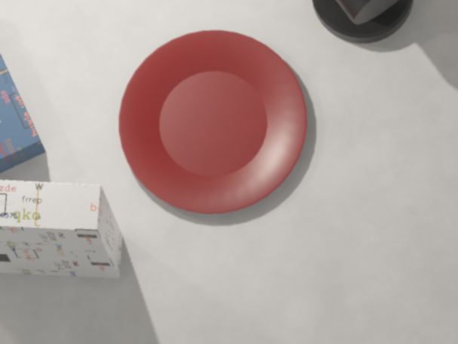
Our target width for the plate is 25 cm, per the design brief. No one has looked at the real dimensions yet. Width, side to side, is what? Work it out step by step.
Depth ≈ 483.3 cm
Endpoints: (118, 121), (306, 121)
Apparent span = 306 - 118 = 188 px
Focal length ≈ 4010 px
Physical span = depth × apparent span / focal length = 483.3 × 188 / 4010 = 22.7 cm
